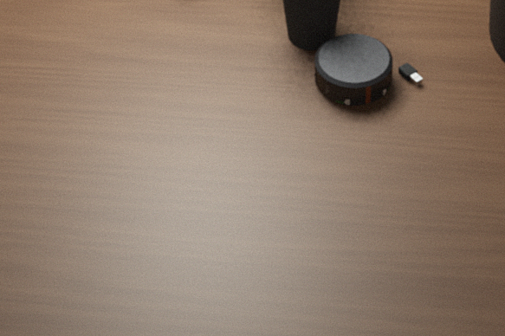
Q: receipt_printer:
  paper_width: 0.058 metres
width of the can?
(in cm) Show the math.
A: Distance from the camera ≈ 247.5 cm
Endpoints: (314, 69), (391, 69)
Span in pixels = 391 − 314 = 77 px
Focal length ≈ 2290 px
Physical span = distance from the camera × span in pixels / focal length = 247.5 × 77 / 2290 = 8.3 cm
